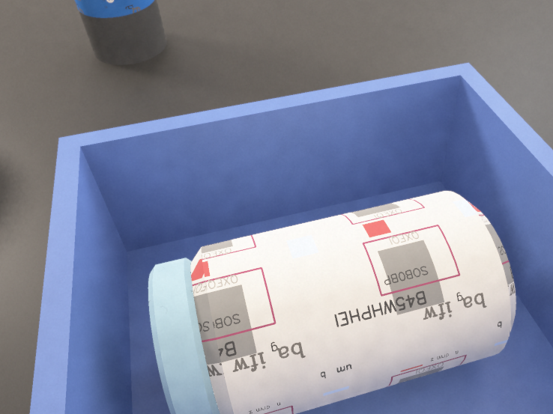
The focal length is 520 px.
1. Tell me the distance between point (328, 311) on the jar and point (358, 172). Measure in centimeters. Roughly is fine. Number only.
12
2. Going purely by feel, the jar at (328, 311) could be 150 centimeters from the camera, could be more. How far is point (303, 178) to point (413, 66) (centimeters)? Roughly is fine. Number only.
18
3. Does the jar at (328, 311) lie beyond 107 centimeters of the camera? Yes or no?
No.
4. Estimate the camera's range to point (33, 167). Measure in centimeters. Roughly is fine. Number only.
35
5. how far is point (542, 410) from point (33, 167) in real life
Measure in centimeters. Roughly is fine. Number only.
32
